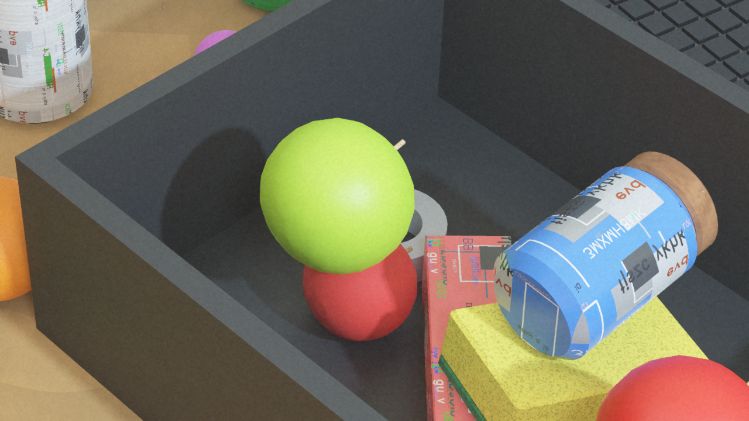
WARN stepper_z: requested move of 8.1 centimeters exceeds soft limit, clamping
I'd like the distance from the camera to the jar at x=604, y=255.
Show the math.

Actual size: about 11.1 cm
Opposite edges: (512, 328), (697, 177)
Size in pixels = sqrt((697 - 512)^2 + (328 - 177)^2) = 239 px
Focal length: about 1990 px
Depth = focal length * actual size / size in pixels = 1990 * 11.1 / 239 = 92.4 cm
